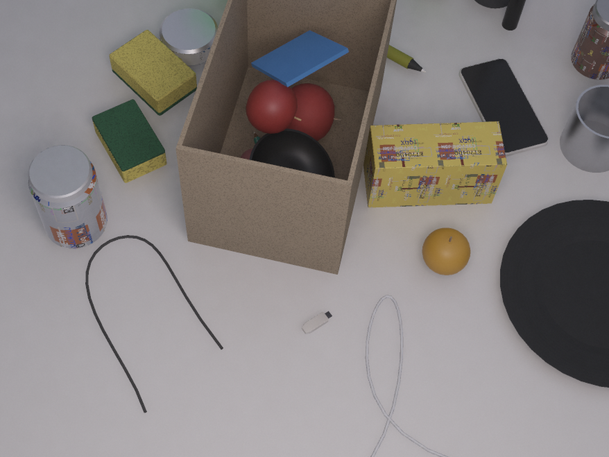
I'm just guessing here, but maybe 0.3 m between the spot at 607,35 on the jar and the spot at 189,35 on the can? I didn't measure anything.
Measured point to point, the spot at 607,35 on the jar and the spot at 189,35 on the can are 0.6 m apart.
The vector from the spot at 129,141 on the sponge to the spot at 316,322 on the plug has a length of 0.4 m.
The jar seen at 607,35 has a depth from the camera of 1.4 m.
